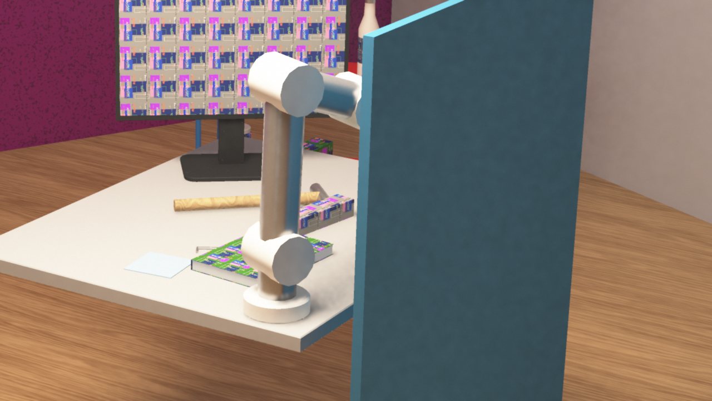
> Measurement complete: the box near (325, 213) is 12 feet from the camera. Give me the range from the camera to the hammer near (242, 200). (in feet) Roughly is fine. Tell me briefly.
12 feet.
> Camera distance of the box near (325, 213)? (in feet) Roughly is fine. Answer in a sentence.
No need to estimate: it's 12 feet.
